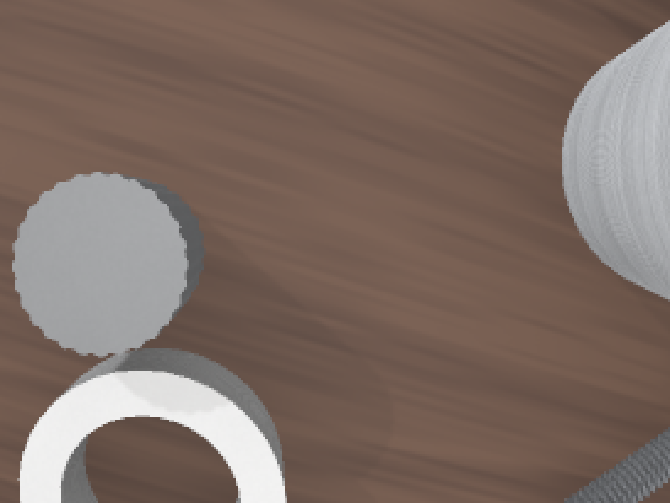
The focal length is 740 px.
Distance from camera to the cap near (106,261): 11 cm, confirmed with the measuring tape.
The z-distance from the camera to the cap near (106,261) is 11 cm.
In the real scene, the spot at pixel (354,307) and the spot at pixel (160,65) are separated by 6.1 cm, point to point.
